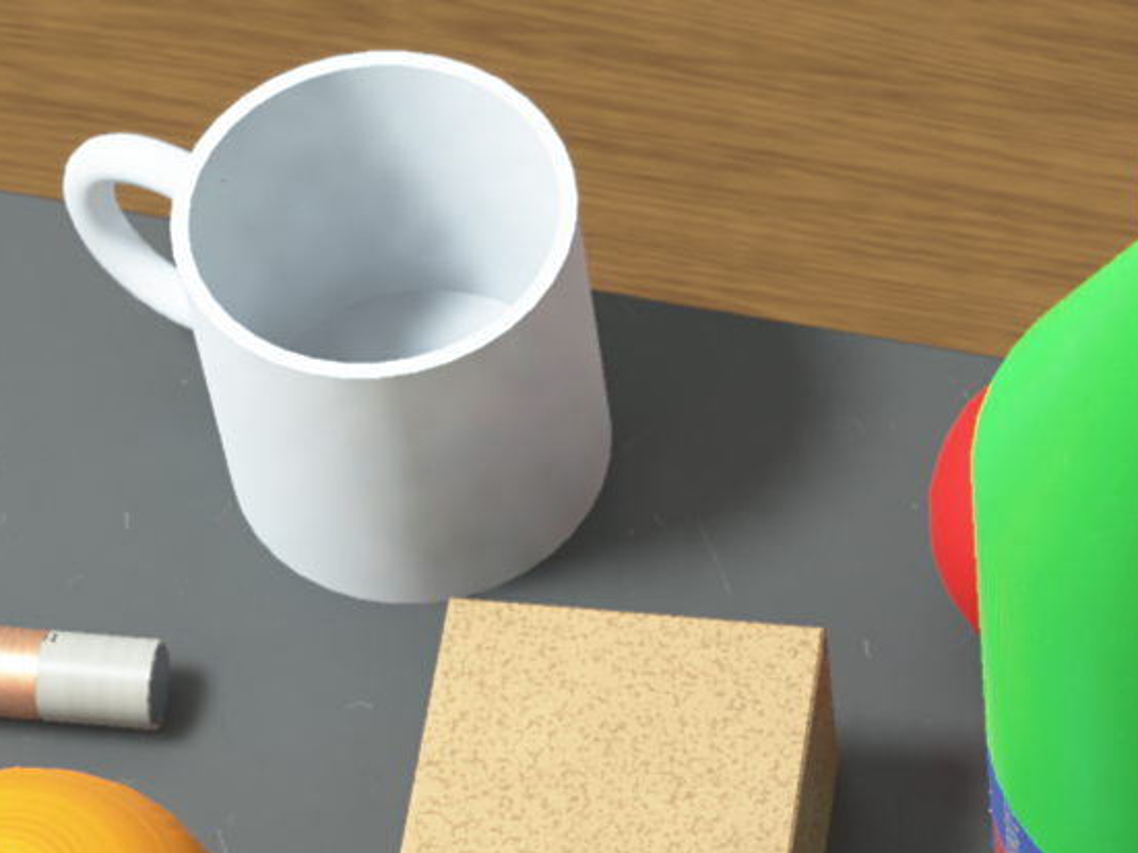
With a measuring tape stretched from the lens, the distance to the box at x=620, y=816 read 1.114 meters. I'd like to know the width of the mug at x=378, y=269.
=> 0.08 meters
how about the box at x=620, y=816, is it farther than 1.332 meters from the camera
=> Nope
